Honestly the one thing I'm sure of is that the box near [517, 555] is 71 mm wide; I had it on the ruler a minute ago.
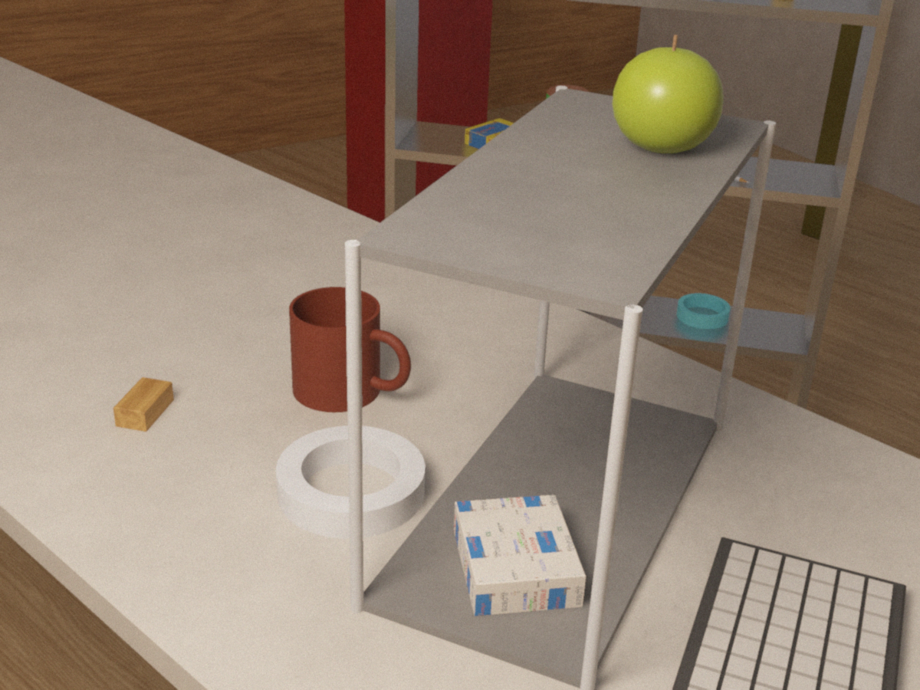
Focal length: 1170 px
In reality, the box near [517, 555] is 71 mm wide.
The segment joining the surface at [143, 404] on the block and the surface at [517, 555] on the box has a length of 326 mm.
